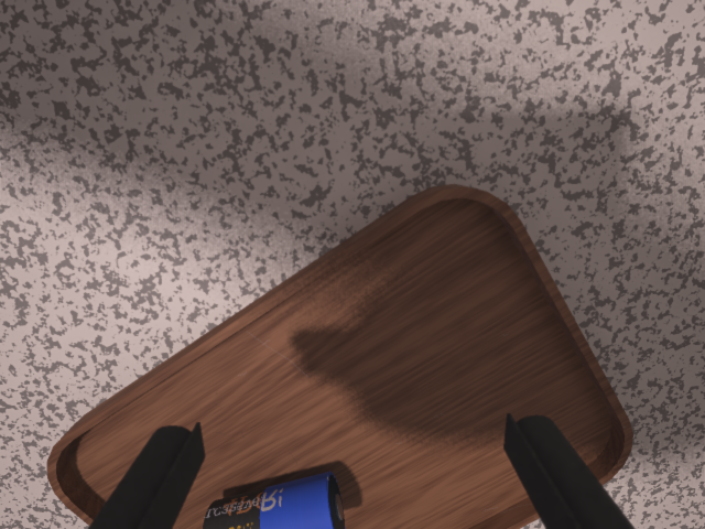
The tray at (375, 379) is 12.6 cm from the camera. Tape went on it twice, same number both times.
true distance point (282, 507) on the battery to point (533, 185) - 12.3 cm
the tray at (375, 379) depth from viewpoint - 12.6 cm
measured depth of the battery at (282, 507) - 12.1 cm
